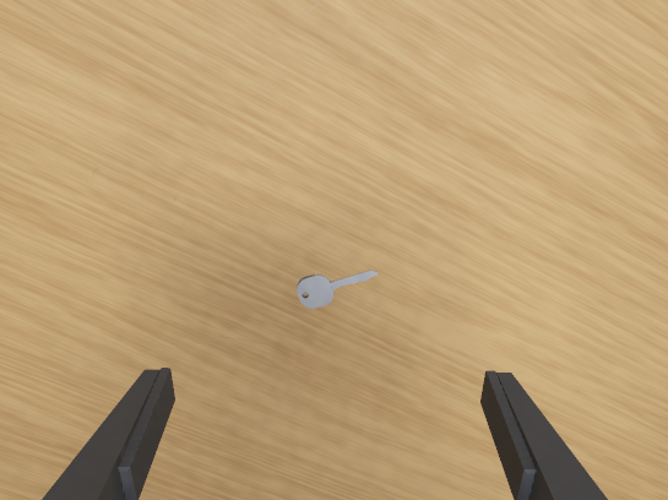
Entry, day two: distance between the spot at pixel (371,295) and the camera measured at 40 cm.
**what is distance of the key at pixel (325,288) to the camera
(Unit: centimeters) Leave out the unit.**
39.2

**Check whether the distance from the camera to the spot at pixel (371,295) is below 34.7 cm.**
No

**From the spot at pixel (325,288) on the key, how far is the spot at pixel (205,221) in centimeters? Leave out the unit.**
9.7

